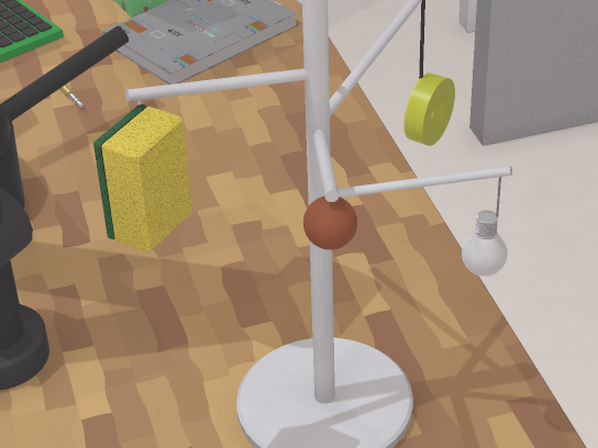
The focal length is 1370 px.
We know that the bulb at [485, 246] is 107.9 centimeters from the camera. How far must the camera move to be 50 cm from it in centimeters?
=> 57.9
